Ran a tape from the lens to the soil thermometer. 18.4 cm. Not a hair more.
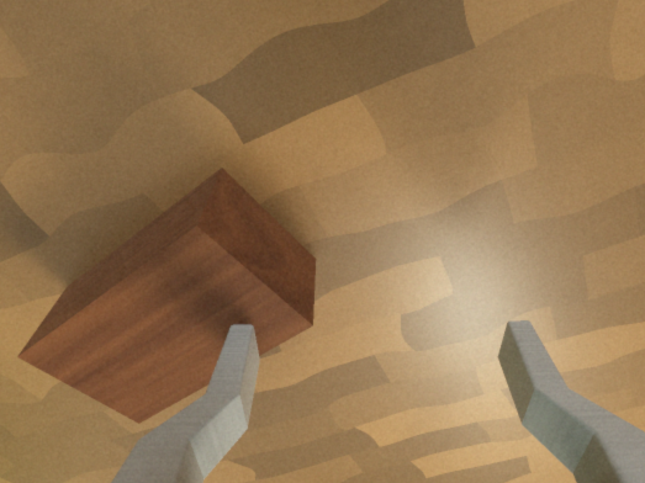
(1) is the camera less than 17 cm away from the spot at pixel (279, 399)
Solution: No.
